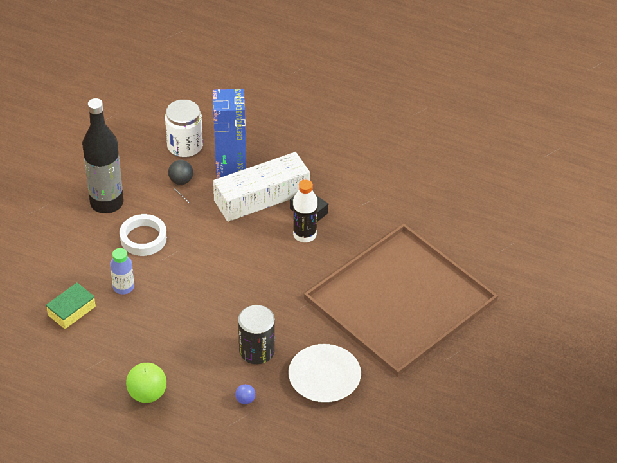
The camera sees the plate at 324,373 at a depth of 3.27 m.
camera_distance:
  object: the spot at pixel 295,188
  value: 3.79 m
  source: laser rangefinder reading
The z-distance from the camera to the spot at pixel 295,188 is 3.79 m.
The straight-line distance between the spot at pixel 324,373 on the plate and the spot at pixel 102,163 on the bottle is 0.71 m.
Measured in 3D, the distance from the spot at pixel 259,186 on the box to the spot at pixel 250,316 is 0.43 m.
